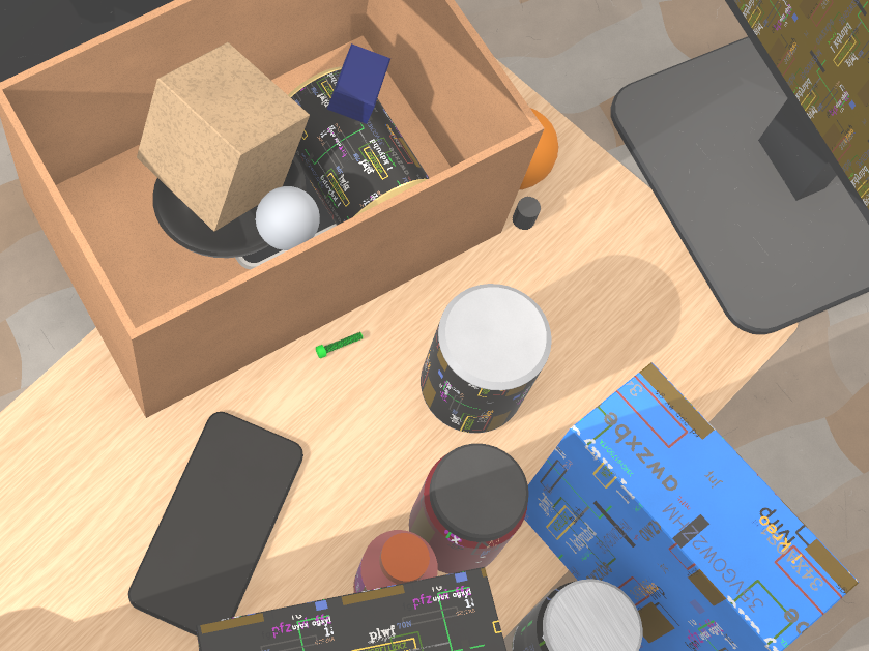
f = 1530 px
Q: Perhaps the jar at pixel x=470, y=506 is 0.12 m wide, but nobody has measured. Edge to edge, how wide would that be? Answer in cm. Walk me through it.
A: Depth ≈ 95.6 cm
Opposite edges: (428, 475), (508, 540)
Apparent size = √((508 − 428)² + (540 − 475)²) = 103 px
Actual size = depth × apparent size ÷ focal length = 95.6 × 103 ÷ 1530 = 6.4 cm
